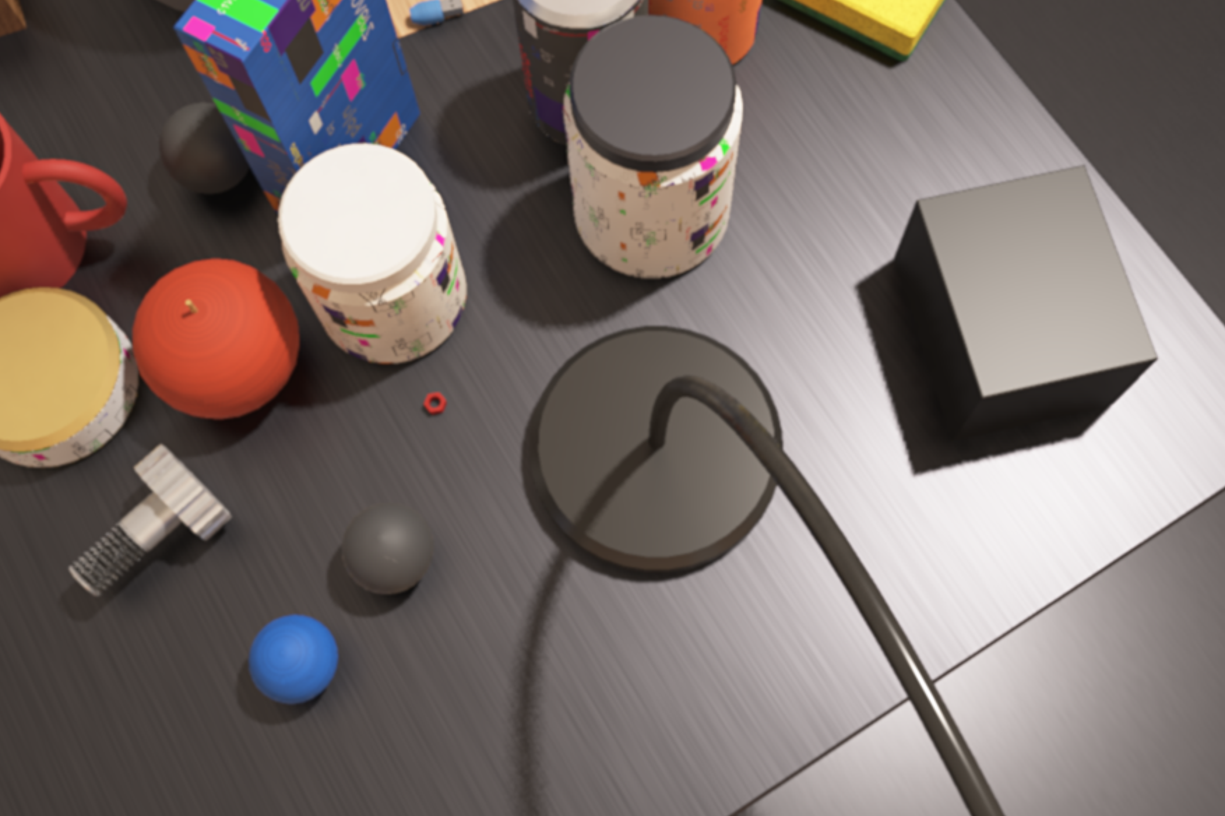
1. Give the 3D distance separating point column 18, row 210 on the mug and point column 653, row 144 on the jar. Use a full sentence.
In the real scene, point column 18, row 210 on the mug and point column 653, row 144 on the jar are separated by 308mm, point to point.
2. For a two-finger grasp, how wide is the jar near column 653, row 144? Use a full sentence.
The width of the jar near column 653, row 144 is 77mm.
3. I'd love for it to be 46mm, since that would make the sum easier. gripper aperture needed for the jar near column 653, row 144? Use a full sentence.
The jar near column 653, row 144 has a width of 77mm.
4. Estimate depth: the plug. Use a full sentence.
The plug sits 776mm from the camera.
